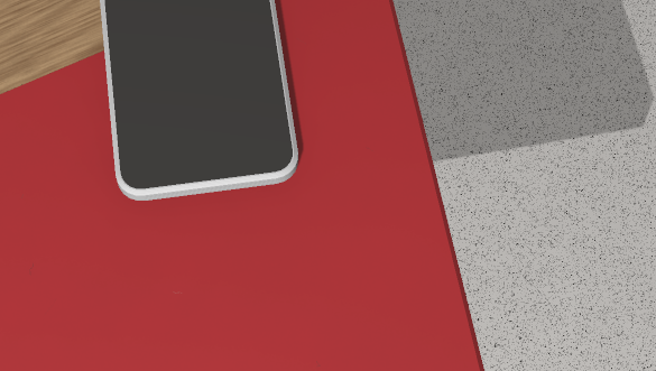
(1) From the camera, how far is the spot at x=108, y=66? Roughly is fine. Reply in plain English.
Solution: Roughly 20 inches.
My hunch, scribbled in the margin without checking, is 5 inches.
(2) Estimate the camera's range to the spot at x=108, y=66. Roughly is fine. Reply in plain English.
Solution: Approximately 20 inches.
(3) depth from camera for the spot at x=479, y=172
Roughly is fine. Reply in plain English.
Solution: I'd say 56 inches.
